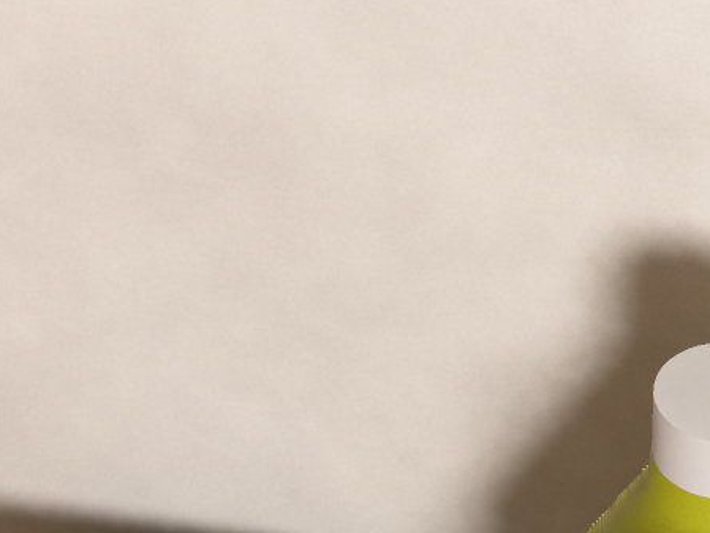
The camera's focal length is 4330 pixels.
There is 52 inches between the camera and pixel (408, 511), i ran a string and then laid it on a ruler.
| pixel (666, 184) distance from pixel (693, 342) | 2.3 inches |
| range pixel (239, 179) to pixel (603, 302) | 4.4 inches |
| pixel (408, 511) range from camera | 52 inches |
